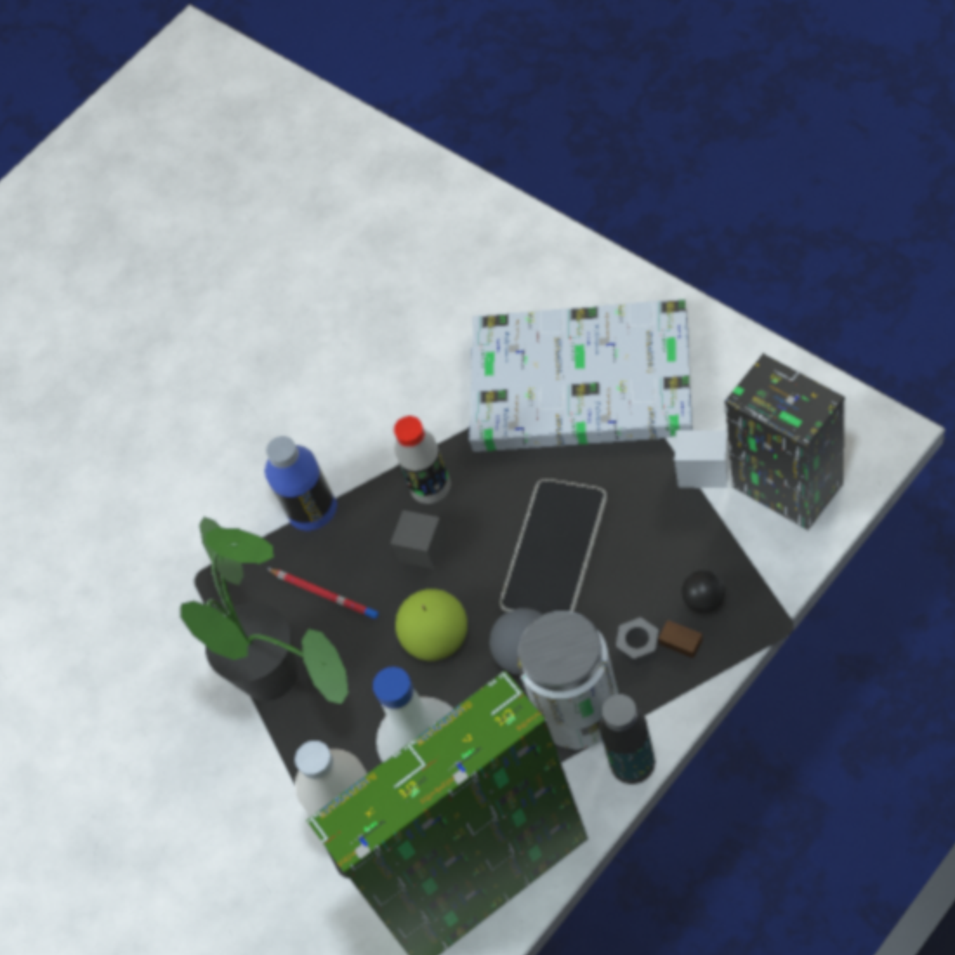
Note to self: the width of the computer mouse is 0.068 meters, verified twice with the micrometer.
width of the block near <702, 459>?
0.05 meters
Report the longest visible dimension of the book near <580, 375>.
0.23 meters
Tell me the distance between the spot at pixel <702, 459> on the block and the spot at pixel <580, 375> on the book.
0.19 meters
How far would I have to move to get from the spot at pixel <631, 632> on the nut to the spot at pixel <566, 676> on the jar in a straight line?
0.18 meters
